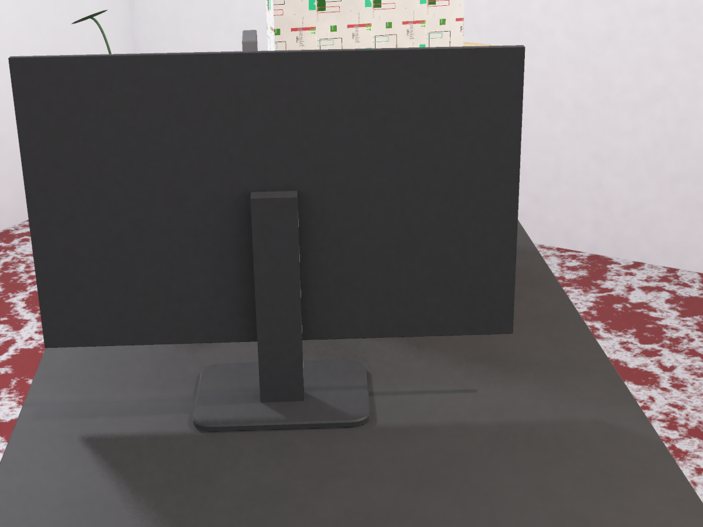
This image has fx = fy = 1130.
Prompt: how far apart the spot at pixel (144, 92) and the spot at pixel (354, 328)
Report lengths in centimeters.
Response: 39

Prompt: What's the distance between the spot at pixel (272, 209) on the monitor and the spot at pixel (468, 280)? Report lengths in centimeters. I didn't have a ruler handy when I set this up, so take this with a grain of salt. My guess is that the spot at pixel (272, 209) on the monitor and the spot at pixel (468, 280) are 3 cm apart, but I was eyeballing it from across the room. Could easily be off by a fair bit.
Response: 26

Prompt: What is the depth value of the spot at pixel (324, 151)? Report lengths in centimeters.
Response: 133

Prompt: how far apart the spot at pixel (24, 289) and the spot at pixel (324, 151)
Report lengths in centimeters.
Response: 310

